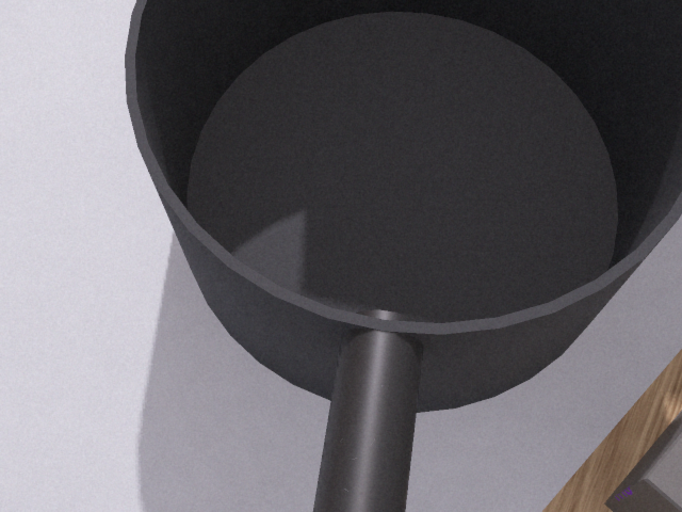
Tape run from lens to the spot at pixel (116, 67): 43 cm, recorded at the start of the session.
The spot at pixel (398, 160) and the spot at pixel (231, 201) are 6.9 cm apart.
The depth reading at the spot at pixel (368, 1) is 42.9 cm.
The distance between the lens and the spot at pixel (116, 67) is 43 cm.
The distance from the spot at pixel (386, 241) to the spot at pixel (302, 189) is 4 cm.
